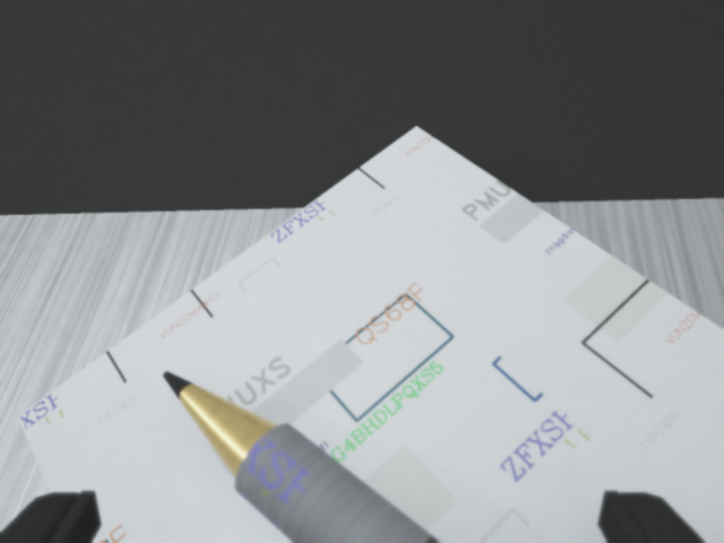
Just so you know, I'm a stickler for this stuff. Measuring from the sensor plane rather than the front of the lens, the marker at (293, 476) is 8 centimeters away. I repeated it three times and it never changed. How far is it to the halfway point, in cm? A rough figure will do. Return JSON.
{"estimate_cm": 4}
